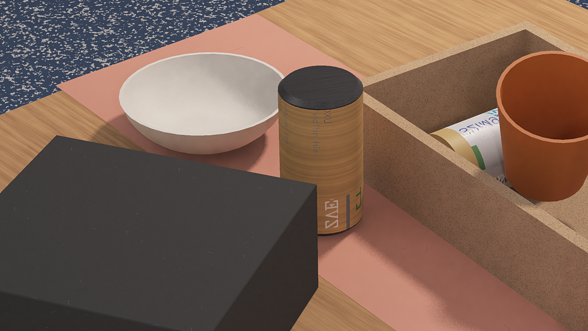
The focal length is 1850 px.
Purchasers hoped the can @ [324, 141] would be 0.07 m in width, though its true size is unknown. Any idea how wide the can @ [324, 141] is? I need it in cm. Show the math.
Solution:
Depth ≈ 144.0 cm
Edges: (279, 150), (363, 150)
Size in pixels = 363 - 279 = 84 px
Actual size = depth * size in pixels / focal length = 144.0 * 84 / 1850 = 6.5 cm
